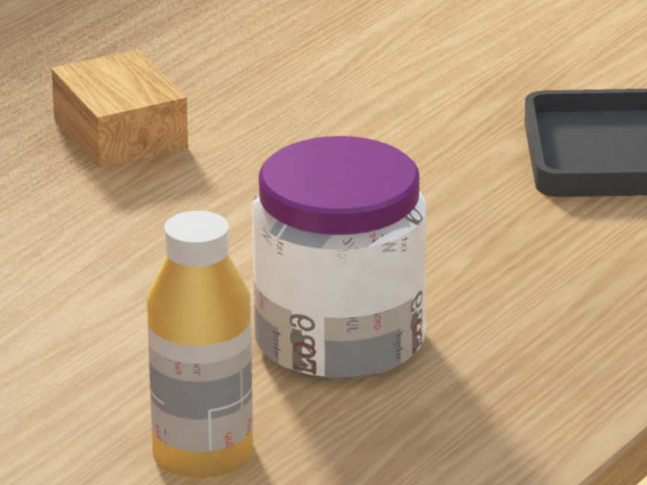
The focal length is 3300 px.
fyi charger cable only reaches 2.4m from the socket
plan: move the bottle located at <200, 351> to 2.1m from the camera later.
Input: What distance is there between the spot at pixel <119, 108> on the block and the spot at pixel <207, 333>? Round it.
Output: approximately 0.3m
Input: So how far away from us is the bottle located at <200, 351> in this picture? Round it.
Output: approximately 1.5m
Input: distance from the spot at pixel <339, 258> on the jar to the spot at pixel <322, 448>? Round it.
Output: approximately 0.1m
